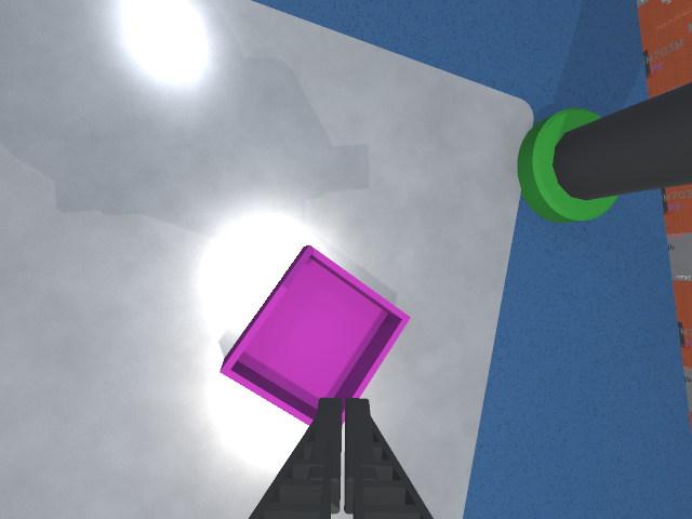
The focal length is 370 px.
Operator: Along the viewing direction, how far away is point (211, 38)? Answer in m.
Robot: 0.241
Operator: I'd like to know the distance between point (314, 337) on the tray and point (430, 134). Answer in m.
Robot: 0.175
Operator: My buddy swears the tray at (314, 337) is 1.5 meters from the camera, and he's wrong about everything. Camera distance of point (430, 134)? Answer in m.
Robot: 0.279
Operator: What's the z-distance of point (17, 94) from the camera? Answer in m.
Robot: 0.216
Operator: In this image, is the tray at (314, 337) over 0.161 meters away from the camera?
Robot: yep
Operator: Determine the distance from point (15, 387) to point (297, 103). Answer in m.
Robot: 0.248
